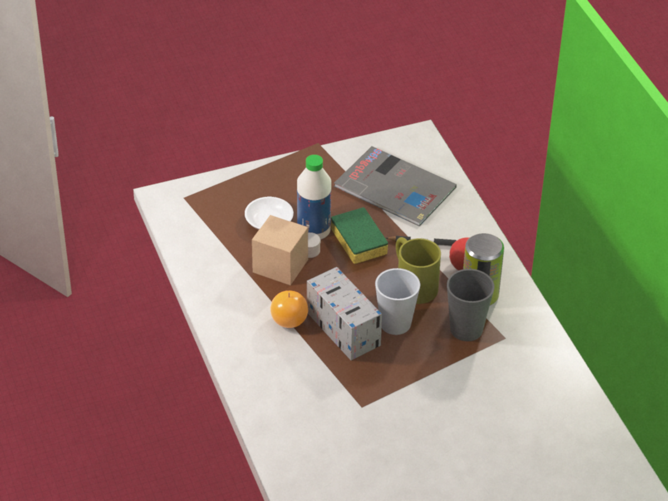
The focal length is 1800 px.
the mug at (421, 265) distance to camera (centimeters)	316
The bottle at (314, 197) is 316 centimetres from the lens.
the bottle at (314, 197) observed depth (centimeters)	316
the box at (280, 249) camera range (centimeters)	310
